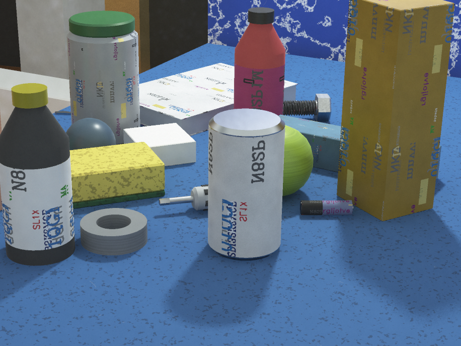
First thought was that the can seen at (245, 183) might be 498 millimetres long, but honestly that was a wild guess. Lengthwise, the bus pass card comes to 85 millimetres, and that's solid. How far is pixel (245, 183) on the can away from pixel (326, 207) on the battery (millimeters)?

Approximately 144 mm.

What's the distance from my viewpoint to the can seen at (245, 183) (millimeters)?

Approximately 801 mm.

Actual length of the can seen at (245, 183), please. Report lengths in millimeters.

Approximately 133 mm.

